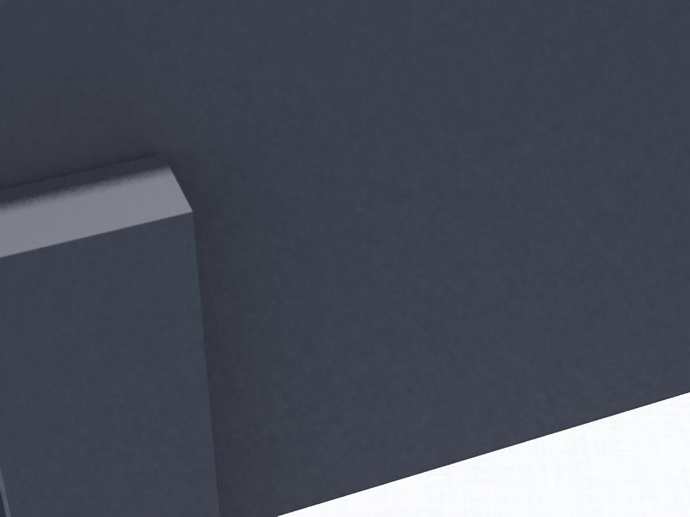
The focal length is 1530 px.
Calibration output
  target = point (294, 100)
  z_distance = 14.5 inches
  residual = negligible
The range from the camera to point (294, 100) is 14.5 inches.
